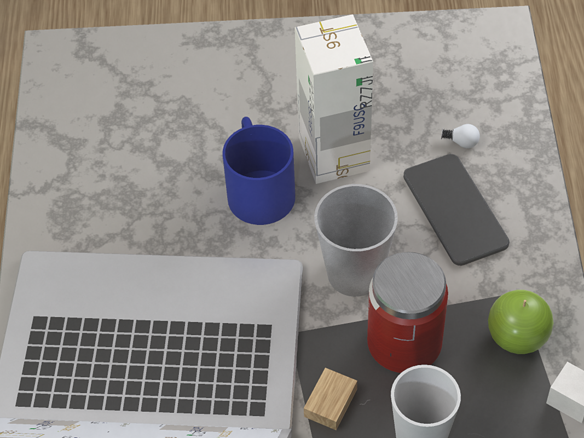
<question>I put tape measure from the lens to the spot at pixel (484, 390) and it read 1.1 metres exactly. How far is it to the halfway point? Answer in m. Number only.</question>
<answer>0.55</answer>
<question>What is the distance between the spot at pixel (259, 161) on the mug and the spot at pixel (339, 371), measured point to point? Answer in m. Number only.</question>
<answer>0.22</answer>
